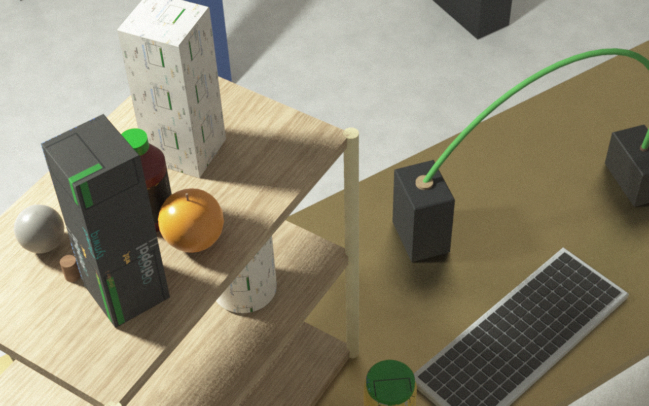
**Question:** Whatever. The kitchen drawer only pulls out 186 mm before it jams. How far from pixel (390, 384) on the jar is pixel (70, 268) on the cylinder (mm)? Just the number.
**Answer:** 533

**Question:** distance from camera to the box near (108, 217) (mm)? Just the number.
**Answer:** 1032

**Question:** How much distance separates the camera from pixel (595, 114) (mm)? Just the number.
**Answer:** 2006

